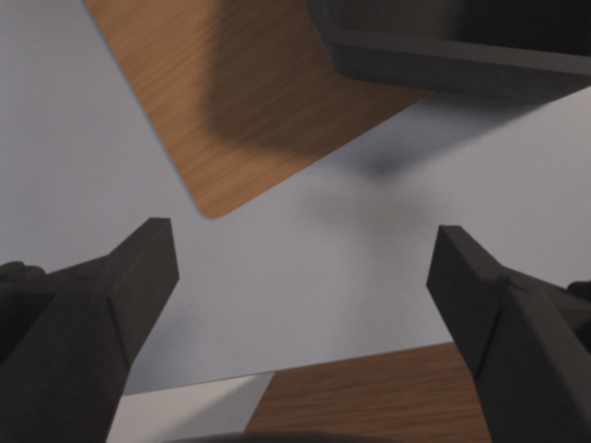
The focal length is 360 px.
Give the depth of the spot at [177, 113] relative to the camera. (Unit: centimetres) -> 22.1 cm.
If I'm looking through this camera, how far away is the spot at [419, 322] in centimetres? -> 20.6 cm.
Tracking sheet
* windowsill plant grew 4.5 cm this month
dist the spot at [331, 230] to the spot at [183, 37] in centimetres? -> 14.5 cm.
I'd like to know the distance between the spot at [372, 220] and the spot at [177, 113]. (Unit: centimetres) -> 13.5 cm.
